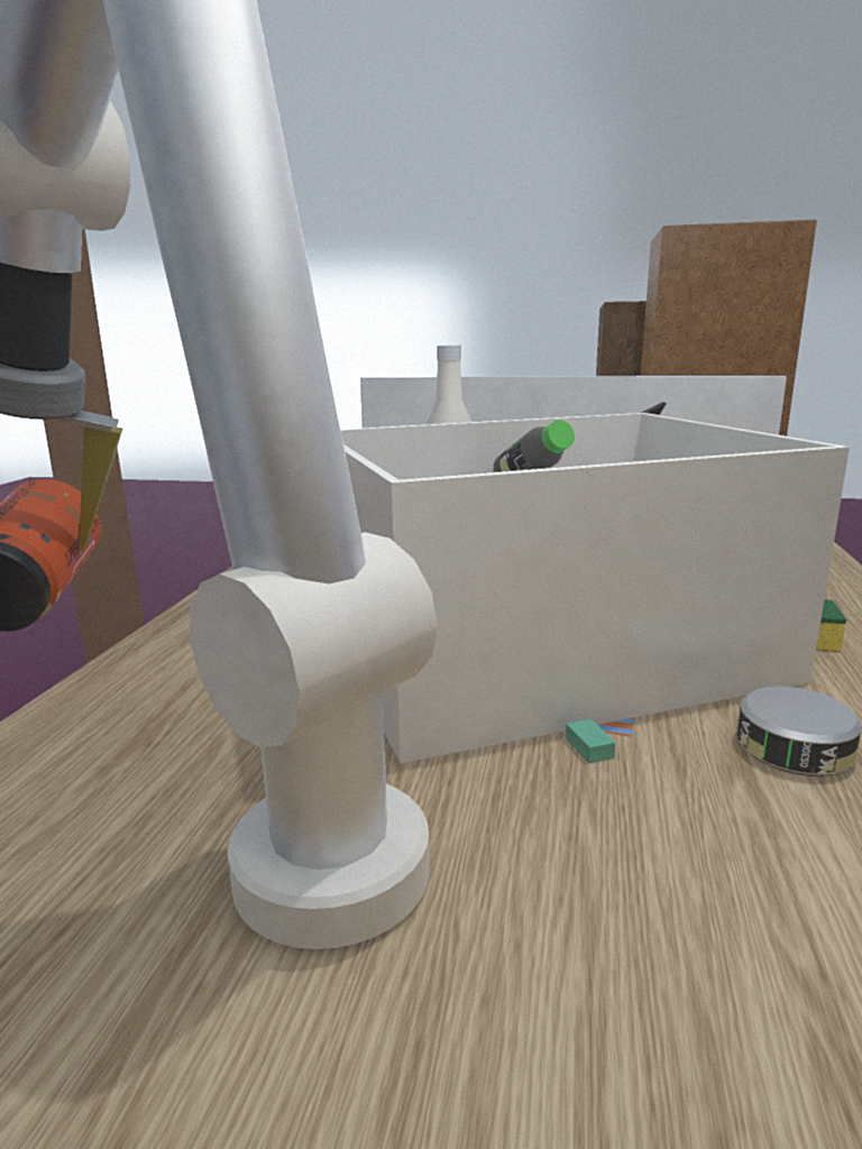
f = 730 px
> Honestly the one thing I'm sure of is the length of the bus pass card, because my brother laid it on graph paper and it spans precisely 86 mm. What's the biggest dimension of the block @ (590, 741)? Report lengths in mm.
around 40 mm
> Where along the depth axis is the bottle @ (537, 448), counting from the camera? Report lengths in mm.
733 mm.
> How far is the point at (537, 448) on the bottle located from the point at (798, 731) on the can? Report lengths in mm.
Looks like 352 mm.
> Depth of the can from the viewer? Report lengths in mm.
It's roughly 537 mm from the lens.
